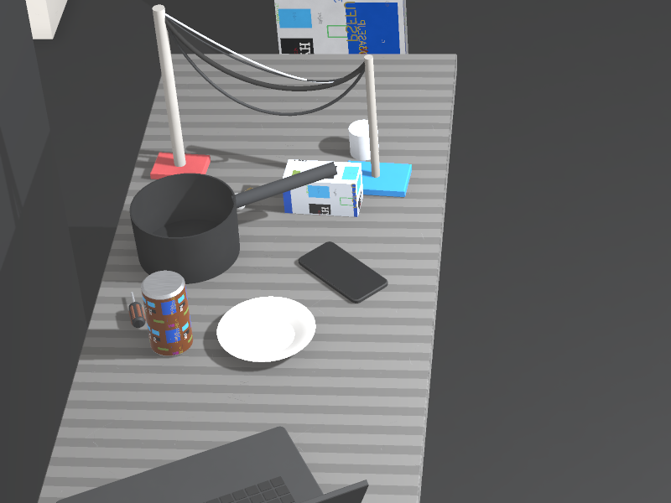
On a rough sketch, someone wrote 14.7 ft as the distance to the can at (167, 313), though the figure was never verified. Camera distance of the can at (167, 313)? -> 9.7 ft
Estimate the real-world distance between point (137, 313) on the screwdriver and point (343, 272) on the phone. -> 1.1 ft
